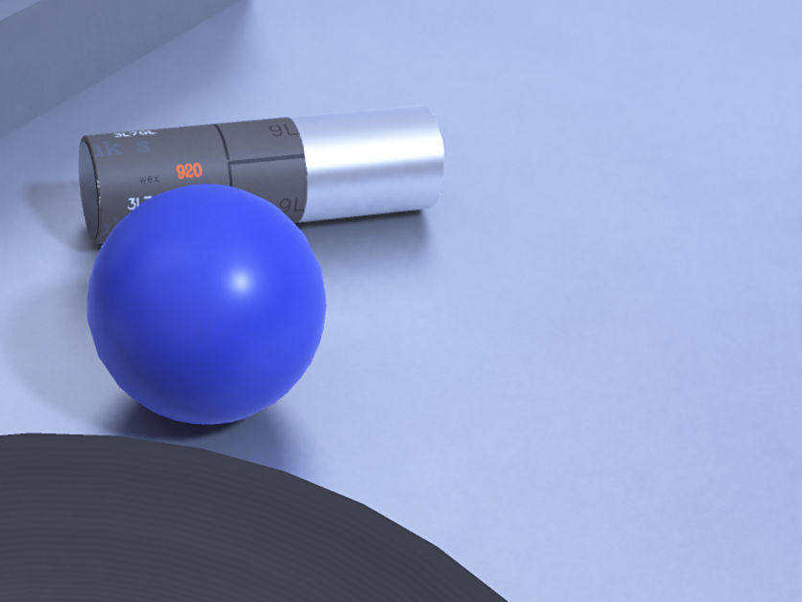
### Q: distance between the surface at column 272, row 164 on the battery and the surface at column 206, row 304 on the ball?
6.9 centimeters

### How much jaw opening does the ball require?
3.8 centimeters

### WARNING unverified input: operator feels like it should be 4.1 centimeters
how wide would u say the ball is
3.8 centimeters

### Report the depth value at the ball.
24.9 centimeters

